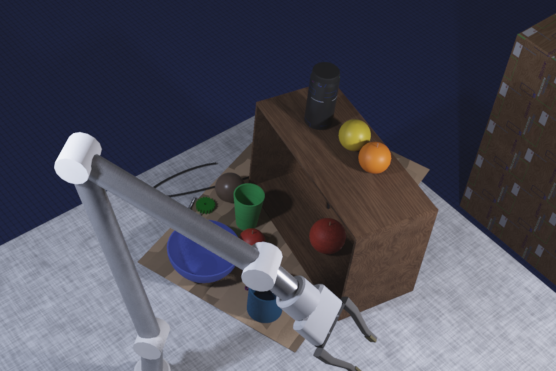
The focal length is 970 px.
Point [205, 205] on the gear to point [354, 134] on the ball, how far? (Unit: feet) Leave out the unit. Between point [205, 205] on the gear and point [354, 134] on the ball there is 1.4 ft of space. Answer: 1.4
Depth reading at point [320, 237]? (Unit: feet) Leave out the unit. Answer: 6.8
